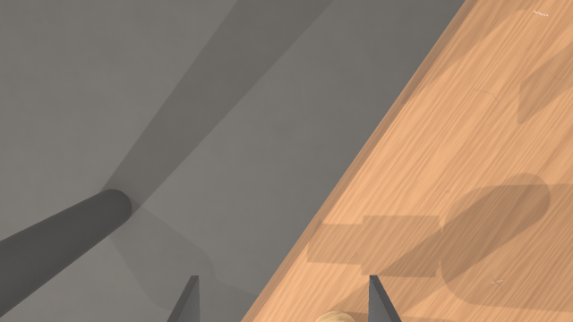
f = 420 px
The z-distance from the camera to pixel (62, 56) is 0.93 meters.
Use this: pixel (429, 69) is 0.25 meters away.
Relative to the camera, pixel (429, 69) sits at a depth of 0.25 meters.
